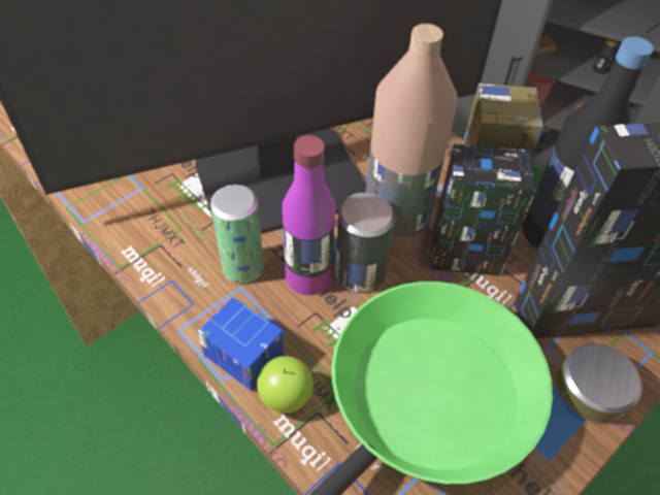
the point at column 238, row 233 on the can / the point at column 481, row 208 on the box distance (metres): 0.28
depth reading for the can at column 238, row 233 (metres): 0.74
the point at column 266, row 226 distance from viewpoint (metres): 0.87
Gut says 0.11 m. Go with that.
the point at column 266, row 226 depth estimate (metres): 0.87
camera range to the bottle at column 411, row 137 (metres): 0.69
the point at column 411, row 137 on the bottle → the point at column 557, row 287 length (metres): 0.22
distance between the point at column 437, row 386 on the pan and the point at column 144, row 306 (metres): 0.37
